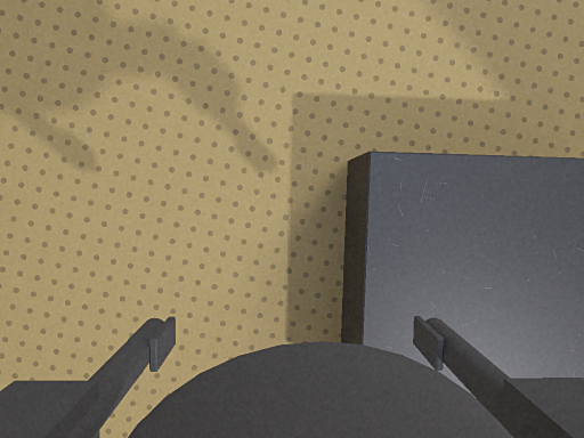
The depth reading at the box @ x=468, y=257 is 20 cm.
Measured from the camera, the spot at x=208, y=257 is 26 cm away.
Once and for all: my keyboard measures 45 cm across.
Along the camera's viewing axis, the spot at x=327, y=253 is 26 cm out.
